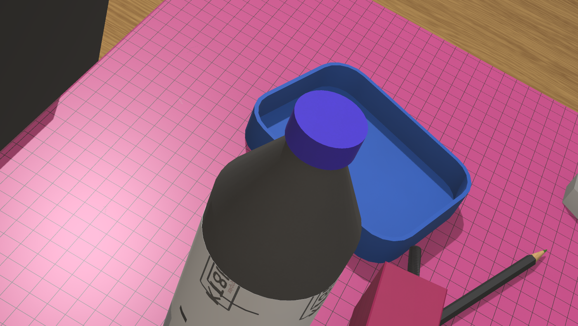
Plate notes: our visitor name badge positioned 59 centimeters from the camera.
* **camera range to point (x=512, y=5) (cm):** 213
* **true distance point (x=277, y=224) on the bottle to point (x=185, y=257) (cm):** 17
